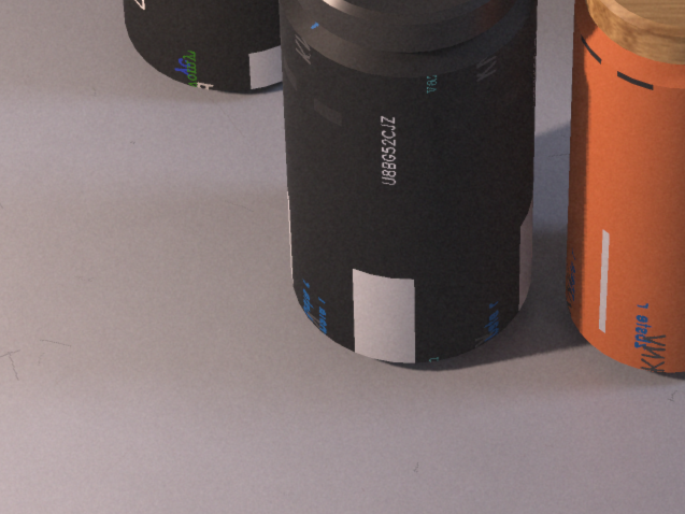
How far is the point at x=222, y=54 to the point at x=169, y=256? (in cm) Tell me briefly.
About 6.7 cm, straight-line.

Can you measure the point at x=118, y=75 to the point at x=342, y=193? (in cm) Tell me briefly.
roughly 15.5 cm

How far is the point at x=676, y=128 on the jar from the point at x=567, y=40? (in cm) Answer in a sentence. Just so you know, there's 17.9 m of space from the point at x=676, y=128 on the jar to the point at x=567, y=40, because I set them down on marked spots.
It looks closer to 17.9 cm, so I'd double-check that 17.9 m.

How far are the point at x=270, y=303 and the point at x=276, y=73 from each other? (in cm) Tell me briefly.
roughly 8.3 cm

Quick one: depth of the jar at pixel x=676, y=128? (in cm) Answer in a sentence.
It's 117.1 cm away.

